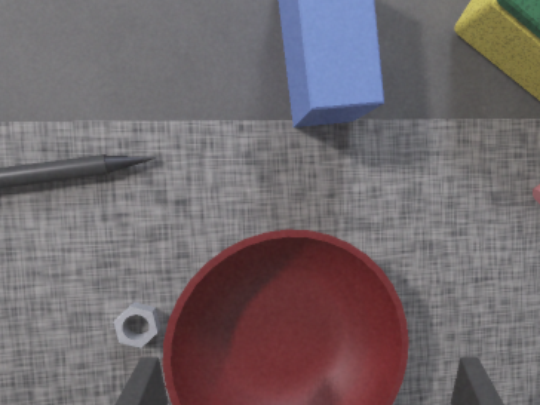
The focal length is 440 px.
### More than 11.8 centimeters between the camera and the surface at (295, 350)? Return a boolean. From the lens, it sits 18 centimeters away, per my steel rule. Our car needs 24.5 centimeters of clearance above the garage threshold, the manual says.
true

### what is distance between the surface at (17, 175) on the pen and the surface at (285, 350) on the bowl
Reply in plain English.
The distance from the surface at (17, 175) on the pen to the surface at (285, 350) on the bowl is 12.1 centimeters.

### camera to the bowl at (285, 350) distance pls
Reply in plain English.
The bowl at (285, 350) is at a depth of 18 centimeters.

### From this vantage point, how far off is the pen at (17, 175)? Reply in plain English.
In camera coordinates, the pen at (17, 175) has a depth of 16.5 centimeters.

